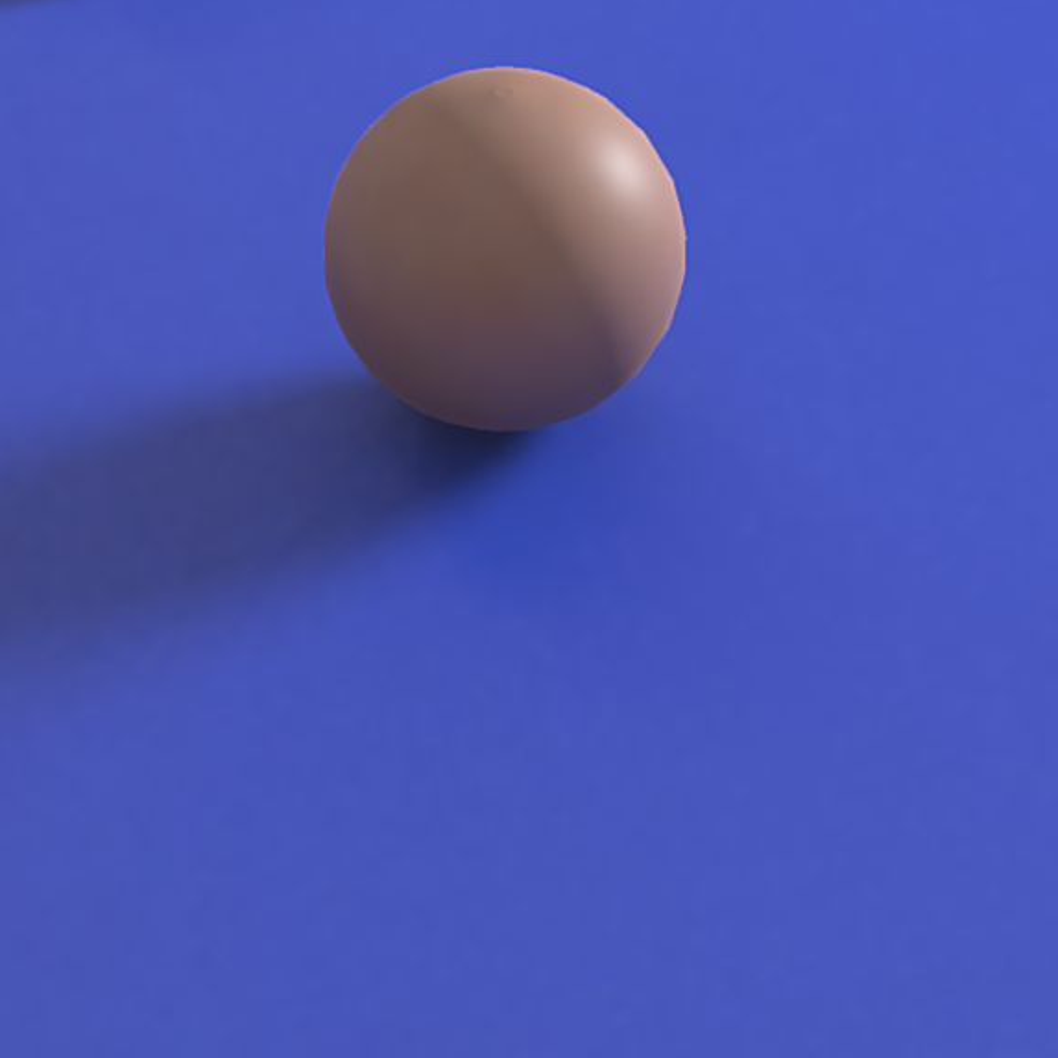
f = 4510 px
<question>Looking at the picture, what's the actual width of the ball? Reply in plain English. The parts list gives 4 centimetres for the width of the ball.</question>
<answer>Edge to edge, the ball spans 4 centimetres.</answer>
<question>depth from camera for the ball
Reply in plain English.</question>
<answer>Measured from the camera, the ball is 49 centimetres away.</answer>
